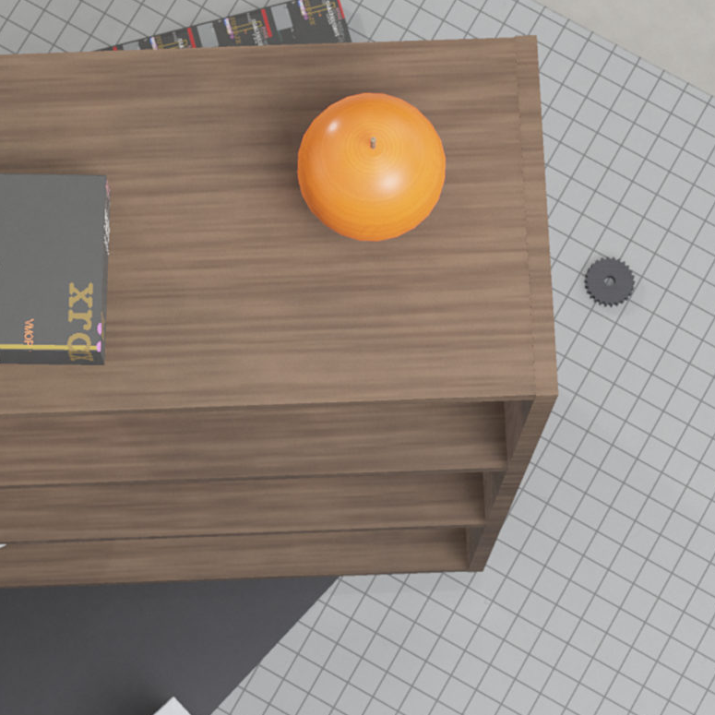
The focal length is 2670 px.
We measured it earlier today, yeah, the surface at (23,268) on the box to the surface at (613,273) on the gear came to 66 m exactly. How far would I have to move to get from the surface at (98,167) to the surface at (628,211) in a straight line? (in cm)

roughly 62.8 cm

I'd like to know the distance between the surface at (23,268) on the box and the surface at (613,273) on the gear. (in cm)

I think there's been a mix-up: it looks like 65.8 cm, not 66 m.

